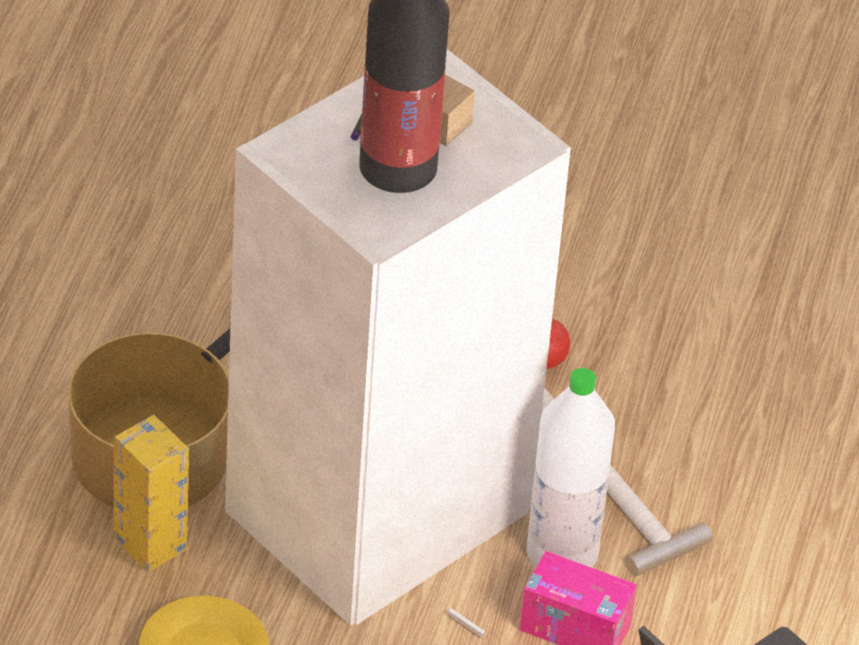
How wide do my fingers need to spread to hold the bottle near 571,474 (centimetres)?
9 centimetres
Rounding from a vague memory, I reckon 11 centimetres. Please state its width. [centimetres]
9 centimetres
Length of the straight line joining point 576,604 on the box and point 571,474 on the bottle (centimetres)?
15 centimetres
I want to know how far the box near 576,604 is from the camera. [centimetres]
505 centimetres
